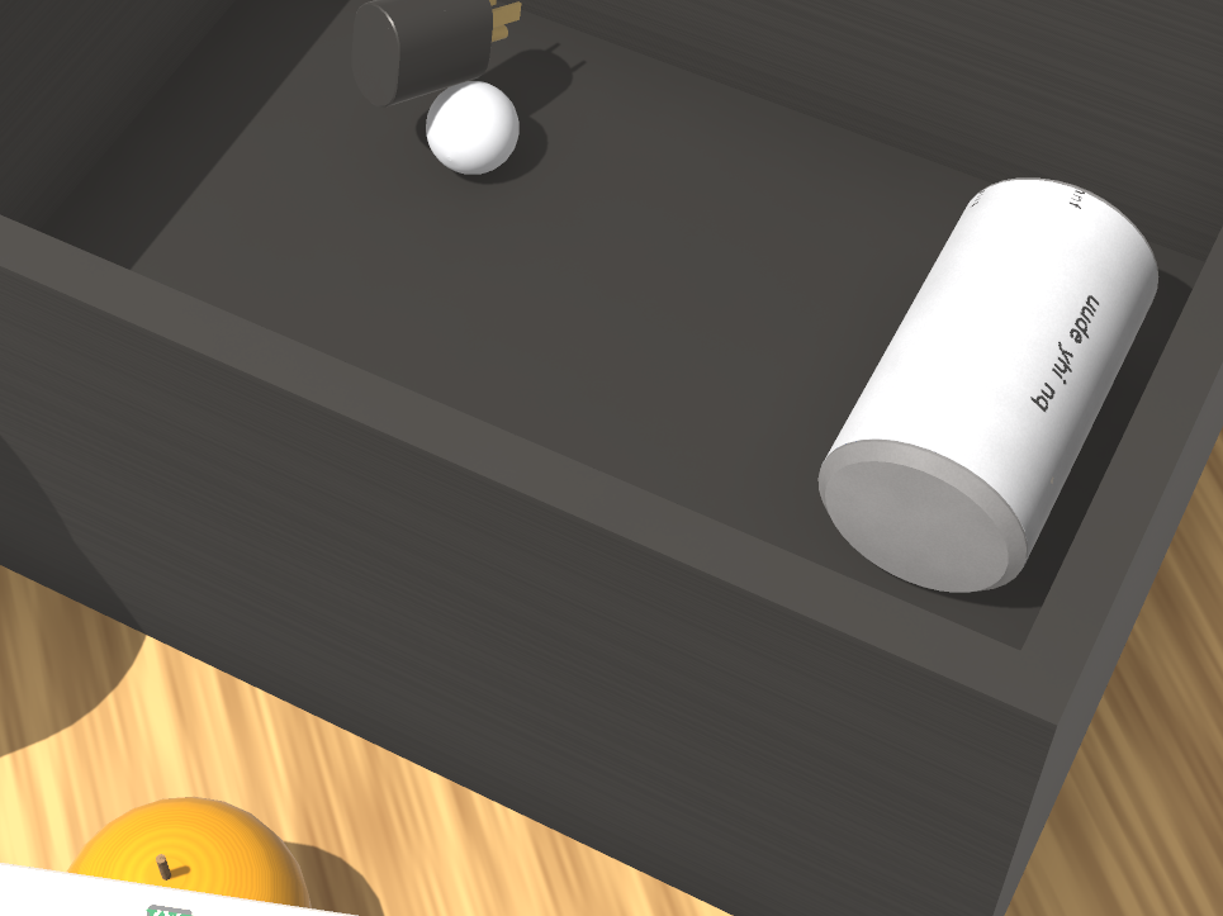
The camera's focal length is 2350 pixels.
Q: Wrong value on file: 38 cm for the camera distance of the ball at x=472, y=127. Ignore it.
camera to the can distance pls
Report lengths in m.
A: Roughly 0.684 meters
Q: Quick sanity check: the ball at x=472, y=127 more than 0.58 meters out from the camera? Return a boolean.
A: True
